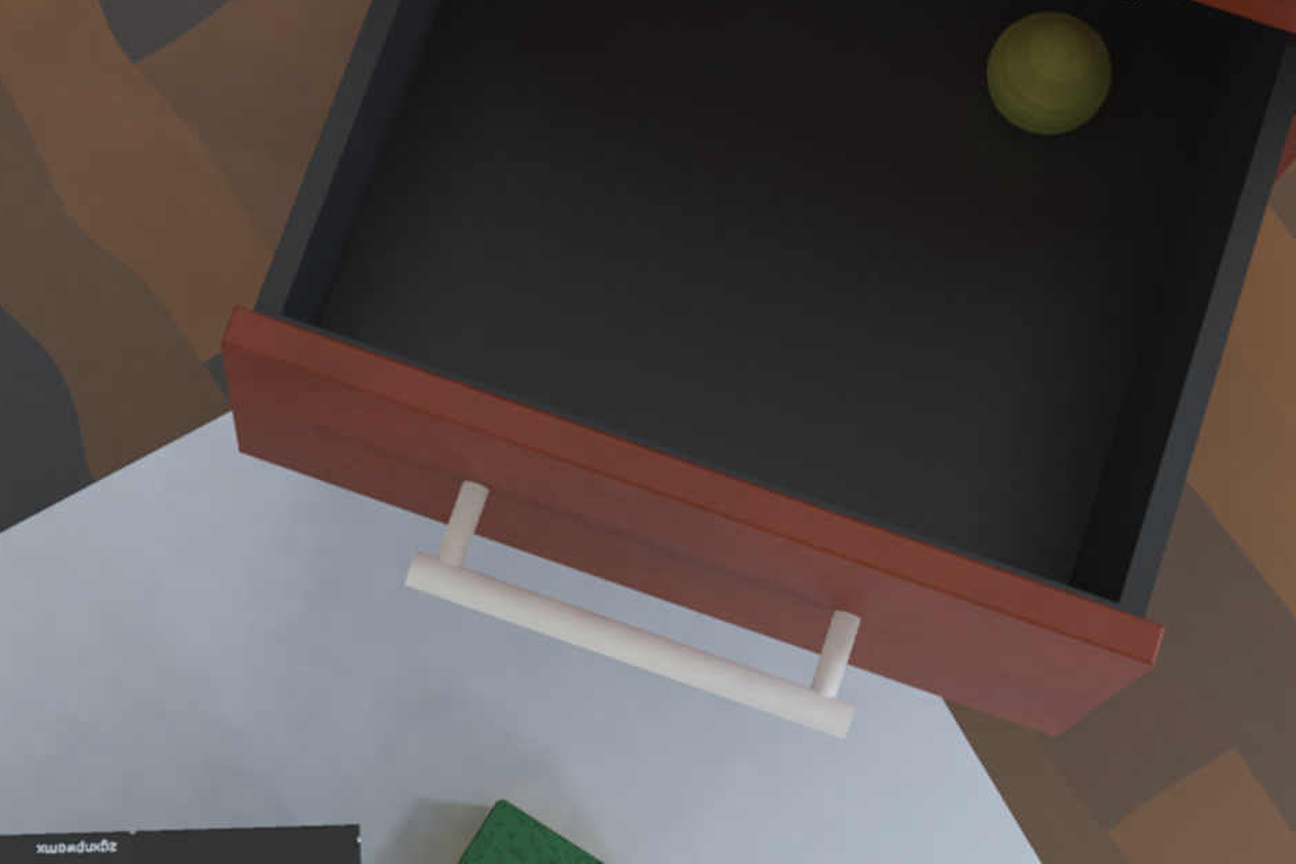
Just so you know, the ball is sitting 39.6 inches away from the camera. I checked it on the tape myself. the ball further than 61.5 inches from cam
No

